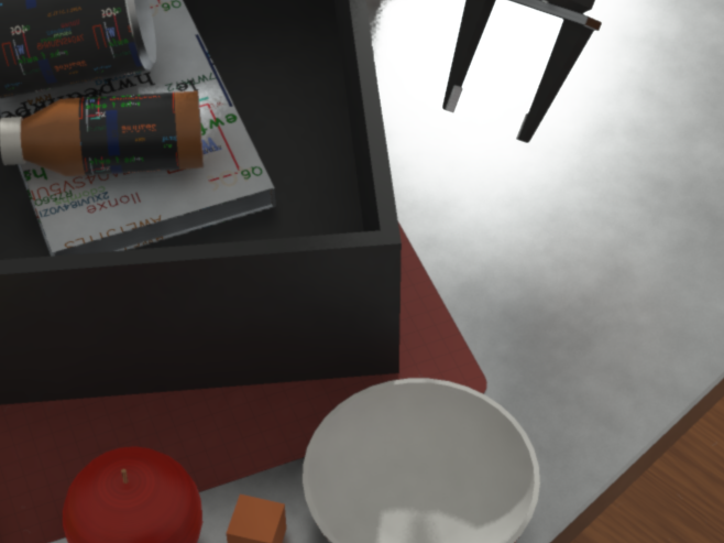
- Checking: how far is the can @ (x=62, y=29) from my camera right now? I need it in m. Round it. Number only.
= 1.1
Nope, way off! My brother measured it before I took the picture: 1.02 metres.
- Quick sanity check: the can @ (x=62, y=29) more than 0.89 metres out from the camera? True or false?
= true
